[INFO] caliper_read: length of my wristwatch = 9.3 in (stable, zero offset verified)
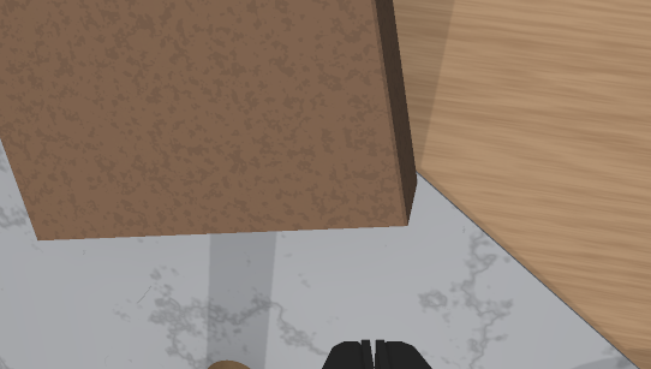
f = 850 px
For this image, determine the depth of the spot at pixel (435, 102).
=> 9.2 in.
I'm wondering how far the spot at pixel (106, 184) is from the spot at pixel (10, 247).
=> 2.9 in.
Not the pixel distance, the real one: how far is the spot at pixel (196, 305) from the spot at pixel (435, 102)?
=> 4.3 in.
